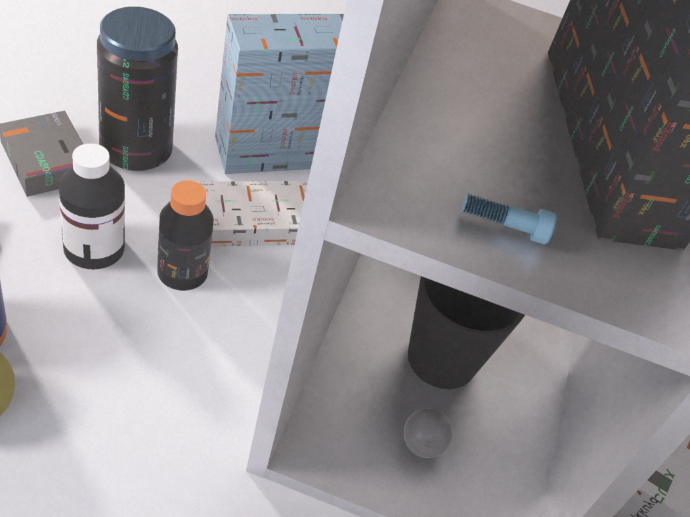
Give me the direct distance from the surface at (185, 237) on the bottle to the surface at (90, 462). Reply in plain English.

I get 20.2 centimetres.

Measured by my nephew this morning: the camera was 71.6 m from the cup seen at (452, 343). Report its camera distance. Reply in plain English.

Roughly 71.6 centimetres. The 71.6 m figure must have the wrong number or unit.

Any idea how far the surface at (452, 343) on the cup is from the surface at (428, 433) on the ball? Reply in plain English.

My estimate is 7.4 centimetres.

